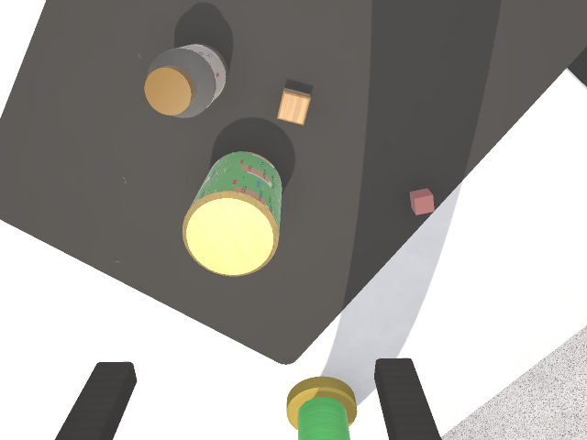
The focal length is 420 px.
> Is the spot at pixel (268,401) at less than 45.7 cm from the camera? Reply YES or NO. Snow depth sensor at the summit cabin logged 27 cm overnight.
NO
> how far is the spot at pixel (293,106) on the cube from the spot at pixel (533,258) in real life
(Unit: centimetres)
31 cm
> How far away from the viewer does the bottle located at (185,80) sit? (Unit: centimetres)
26.7 cm
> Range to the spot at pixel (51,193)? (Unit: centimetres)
41.9 cm
